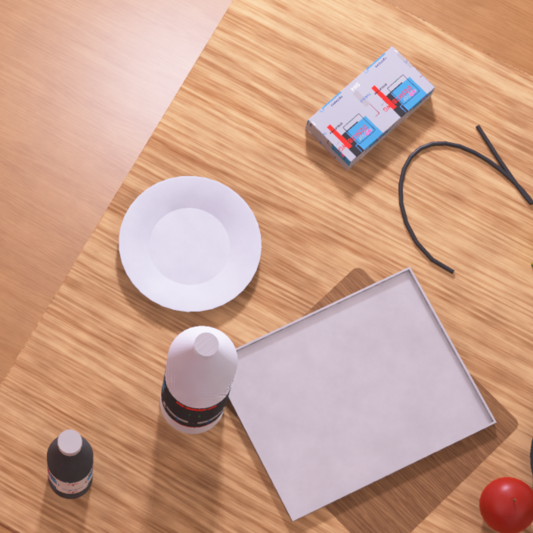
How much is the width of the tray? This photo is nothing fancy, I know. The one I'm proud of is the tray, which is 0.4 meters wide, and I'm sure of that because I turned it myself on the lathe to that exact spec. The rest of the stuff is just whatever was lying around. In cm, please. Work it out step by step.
Real span = 40.0 cm (from the question)
There's nothing to calculate: the width is 40.0 cm.
